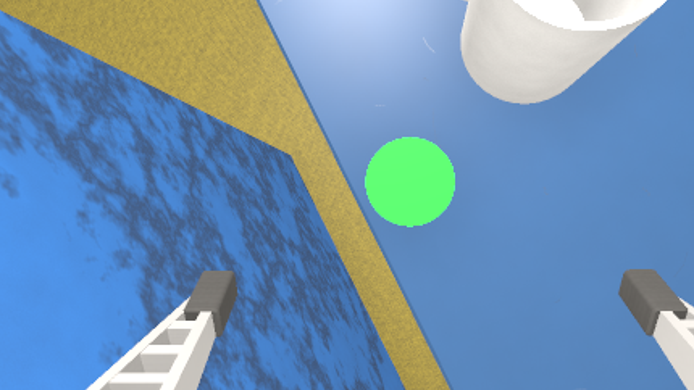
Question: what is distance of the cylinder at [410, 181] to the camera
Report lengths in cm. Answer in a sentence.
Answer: That's 24.7 cm.

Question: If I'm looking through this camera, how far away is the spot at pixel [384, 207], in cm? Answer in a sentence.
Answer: It's 24.8 cm away.

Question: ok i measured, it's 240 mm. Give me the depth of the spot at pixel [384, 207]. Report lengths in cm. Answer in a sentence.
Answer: The camera is 24 cm from the spot at pixel [384, 207].

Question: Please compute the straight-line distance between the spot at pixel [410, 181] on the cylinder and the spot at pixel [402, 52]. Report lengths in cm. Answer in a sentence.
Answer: It comes to 7.7 cm.

